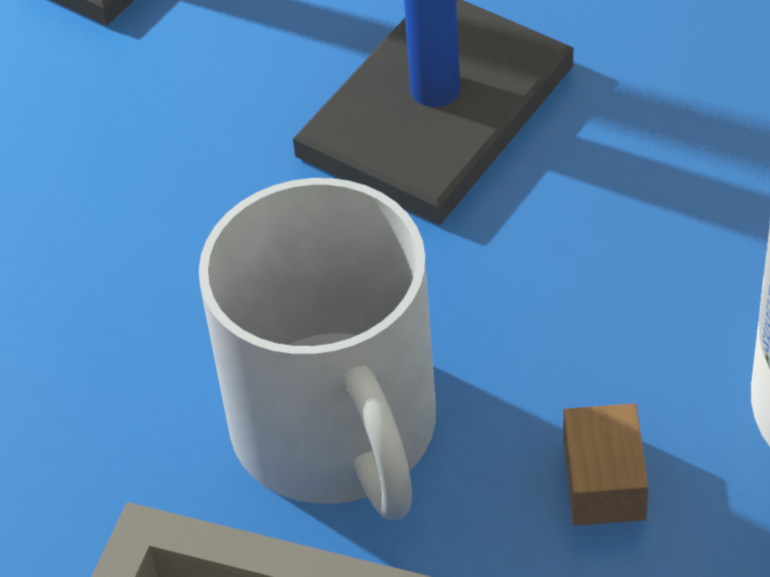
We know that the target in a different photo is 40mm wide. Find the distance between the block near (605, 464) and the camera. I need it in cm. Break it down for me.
Real span ~ 2.7 cm
Opposite edges: (566, 467), (644, 461)
Span in pixels = sqrt((644 - 566)**2 + (467 - 461)**2) = 78 px
Focal length ~ 2160 px
Depth = focal length * real span / span in pixels = 2160 * 2.7 / 78 = 74.8 cm
